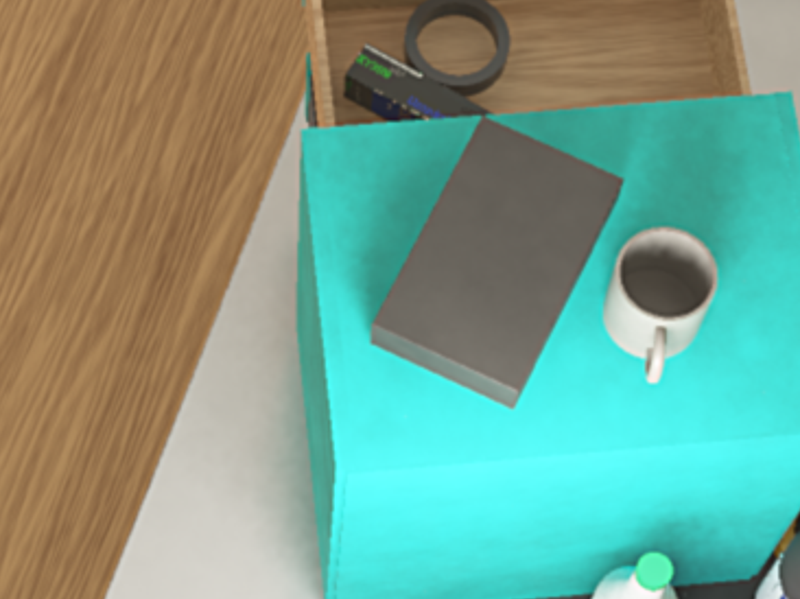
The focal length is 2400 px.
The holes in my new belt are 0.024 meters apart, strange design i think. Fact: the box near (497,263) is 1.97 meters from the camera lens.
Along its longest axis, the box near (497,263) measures 0.22 meters.
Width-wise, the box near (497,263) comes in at 0.13 meters.
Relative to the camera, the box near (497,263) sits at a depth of 1.97 meters.
